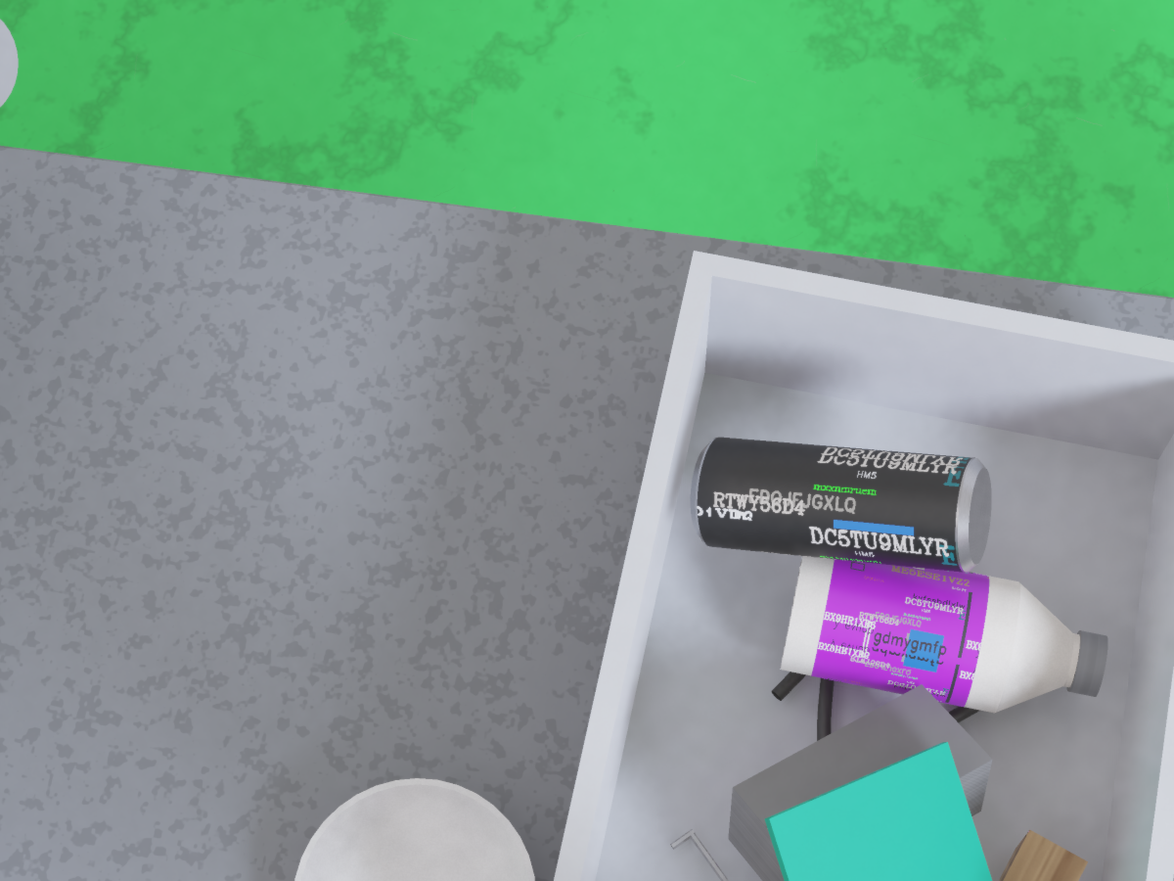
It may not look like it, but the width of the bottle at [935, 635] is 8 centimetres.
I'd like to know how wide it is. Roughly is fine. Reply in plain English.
The span of the bottle at [935, 635] from edge to edge is 8 centimetres.
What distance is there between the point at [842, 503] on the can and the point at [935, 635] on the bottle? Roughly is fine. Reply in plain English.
Measured point to point, the point at [842, 503] on the can and the point at [935, 635] on the bottle are 11 centimetres apart.
